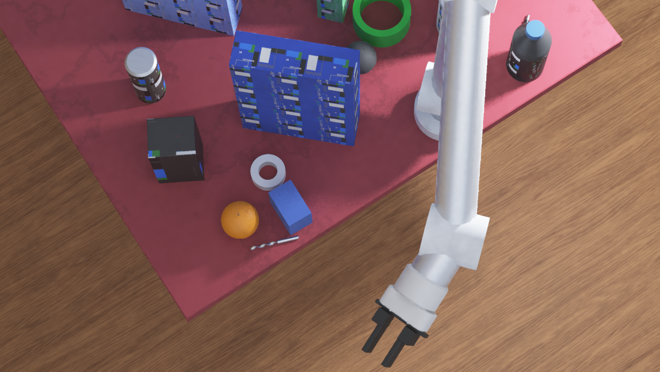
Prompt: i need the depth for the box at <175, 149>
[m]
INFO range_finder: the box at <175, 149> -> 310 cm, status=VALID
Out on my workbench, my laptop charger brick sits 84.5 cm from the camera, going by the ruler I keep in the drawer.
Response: 3.1m

